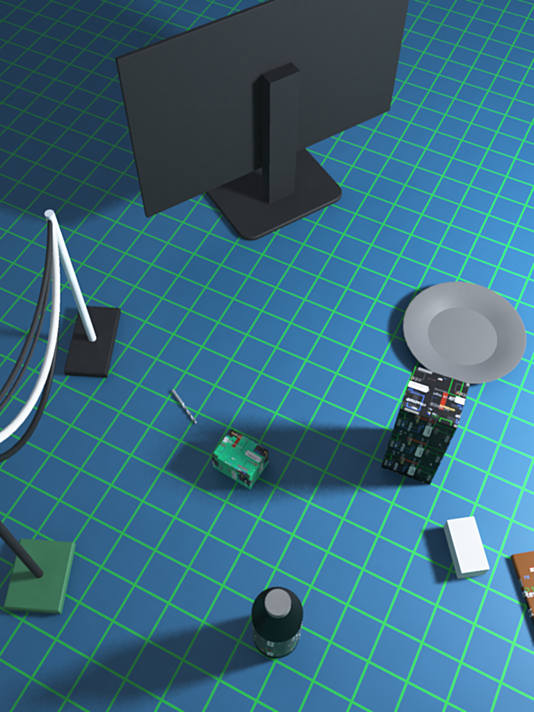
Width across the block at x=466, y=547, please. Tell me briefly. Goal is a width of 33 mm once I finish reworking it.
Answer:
Roughly 44 mm.
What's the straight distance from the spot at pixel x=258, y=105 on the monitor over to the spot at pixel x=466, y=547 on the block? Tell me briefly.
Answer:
approx 754 mm
